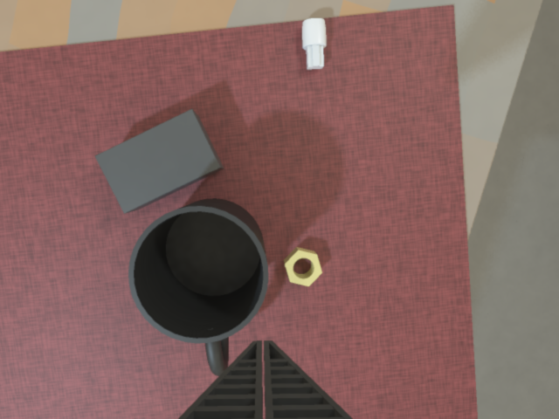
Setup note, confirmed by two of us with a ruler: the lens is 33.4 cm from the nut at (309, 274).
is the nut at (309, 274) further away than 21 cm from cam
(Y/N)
Y
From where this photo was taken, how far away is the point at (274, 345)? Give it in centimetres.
14 cm from the camera.
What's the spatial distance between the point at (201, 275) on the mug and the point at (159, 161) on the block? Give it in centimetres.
Straight line: 10.9 cm.
